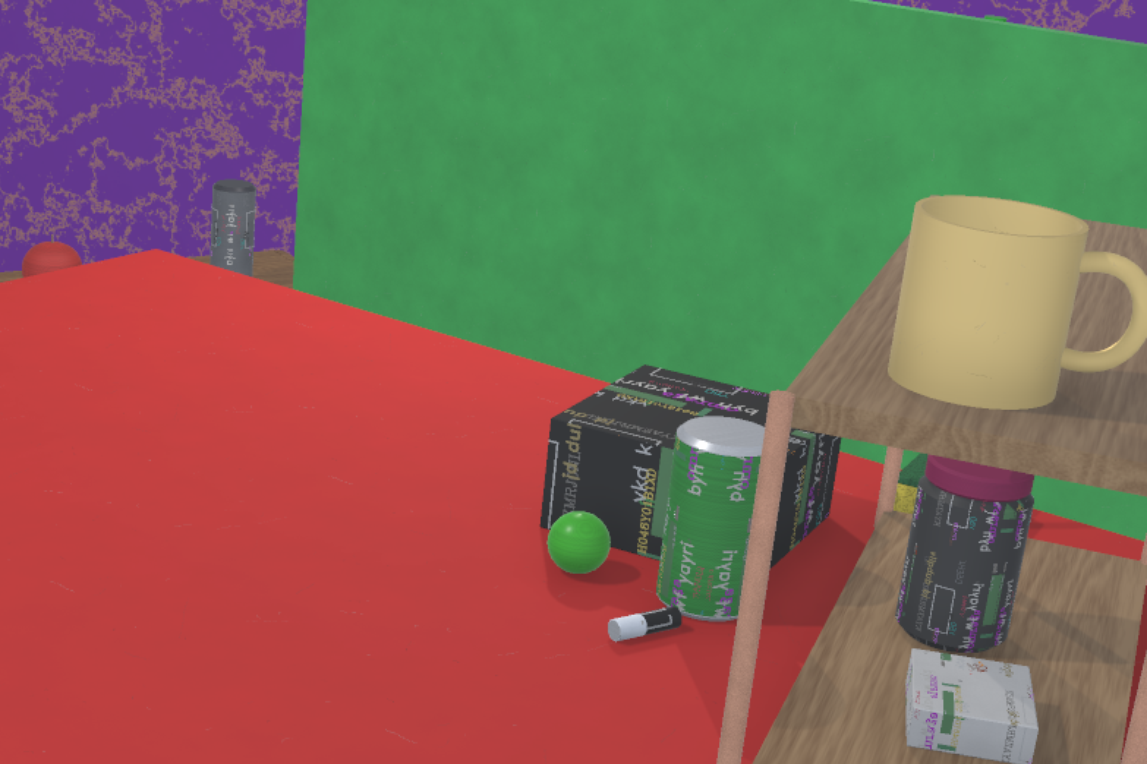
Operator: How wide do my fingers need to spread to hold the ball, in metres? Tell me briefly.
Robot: About 0.041 m.
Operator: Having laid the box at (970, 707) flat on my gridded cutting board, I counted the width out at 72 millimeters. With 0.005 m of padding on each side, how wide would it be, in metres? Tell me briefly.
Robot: That comes to 0.082 m.
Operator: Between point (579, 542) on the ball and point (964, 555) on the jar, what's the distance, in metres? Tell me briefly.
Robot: Straight line: 0.254 m.
